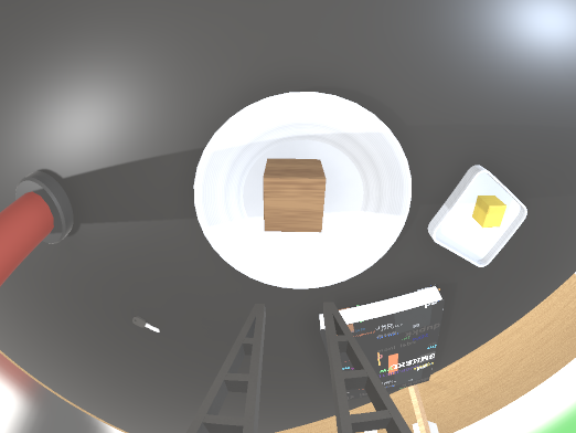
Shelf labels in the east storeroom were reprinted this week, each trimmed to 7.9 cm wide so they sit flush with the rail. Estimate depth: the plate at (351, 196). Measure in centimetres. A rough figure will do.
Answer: 26 cm
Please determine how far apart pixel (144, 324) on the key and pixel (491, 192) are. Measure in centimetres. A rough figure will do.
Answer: 47 cm
